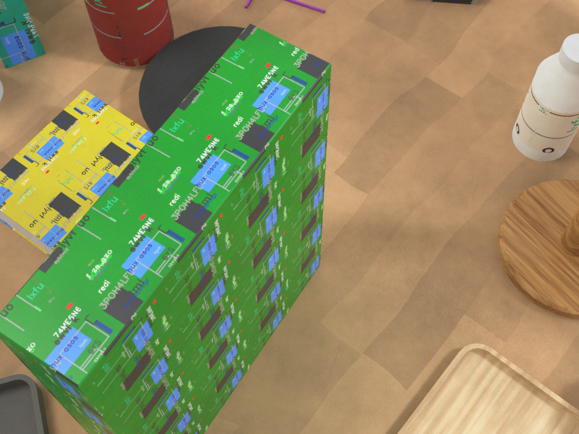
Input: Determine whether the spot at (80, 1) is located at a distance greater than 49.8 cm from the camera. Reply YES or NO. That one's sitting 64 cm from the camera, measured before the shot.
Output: YES
